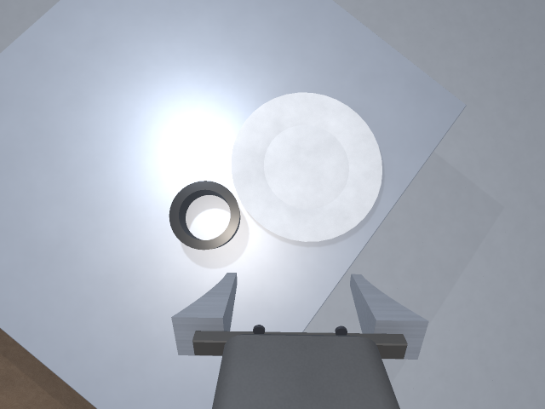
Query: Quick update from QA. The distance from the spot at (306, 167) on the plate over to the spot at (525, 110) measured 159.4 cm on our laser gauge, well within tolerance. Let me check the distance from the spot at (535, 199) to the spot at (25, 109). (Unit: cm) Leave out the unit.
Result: 190.8
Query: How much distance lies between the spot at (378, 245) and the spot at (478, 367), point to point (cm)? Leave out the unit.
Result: 67.4
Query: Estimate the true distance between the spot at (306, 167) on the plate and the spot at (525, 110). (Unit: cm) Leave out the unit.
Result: 159.4
